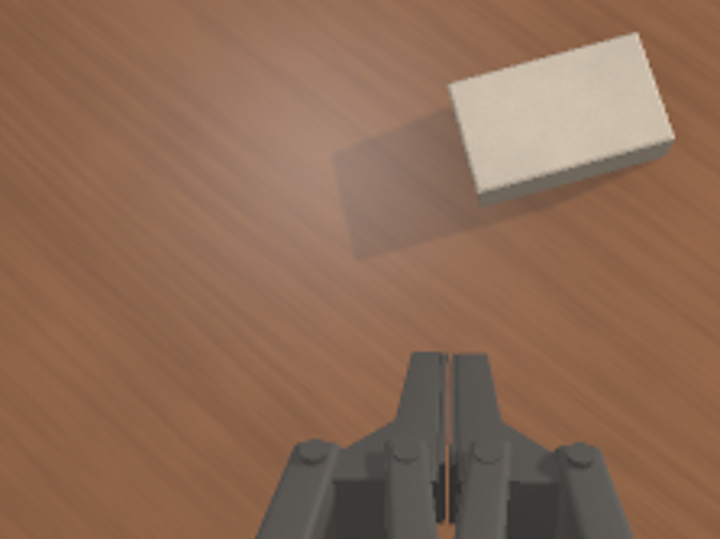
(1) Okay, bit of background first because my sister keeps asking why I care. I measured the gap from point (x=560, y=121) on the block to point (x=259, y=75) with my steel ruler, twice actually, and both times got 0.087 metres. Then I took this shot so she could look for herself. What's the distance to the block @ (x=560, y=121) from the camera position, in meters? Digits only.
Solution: 0.217
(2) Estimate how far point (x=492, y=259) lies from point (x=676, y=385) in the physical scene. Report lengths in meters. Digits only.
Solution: 0.056
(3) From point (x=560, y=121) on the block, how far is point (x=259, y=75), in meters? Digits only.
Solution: 0.087
